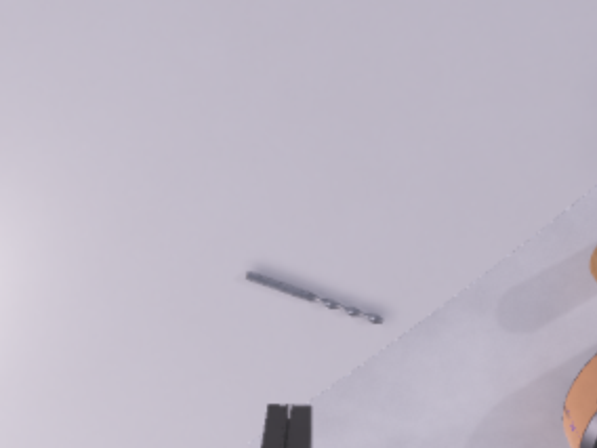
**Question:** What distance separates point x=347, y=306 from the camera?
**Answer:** 24.7 cm

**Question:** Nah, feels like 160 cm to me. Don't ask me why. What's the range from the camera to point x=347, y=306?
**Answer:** 24.7 cm

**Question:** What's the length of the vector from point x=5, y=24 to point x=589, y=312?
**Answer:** 26.2 cm

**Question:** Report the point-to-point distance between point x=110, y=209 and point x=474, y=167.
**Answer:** 14.1 cm

